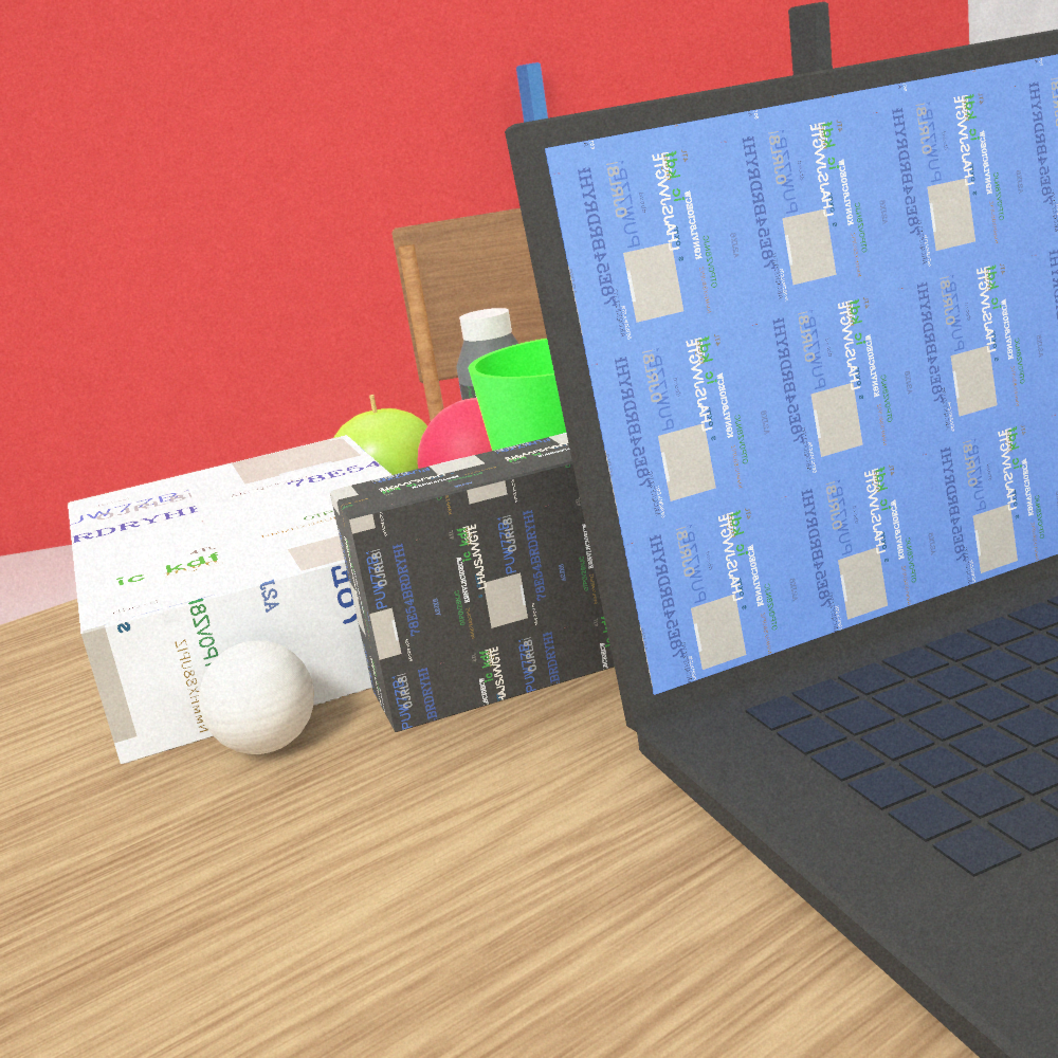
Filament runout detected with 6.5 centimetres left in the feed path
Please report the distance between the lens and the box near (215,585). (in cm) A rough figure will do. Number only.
49
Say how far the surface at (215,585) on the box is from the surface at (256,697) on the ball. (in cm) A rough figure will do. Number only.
6
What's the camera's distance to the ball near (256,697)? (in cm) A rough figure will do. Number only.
45
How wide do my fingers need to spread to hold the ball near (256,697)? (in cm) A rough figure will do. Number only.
4
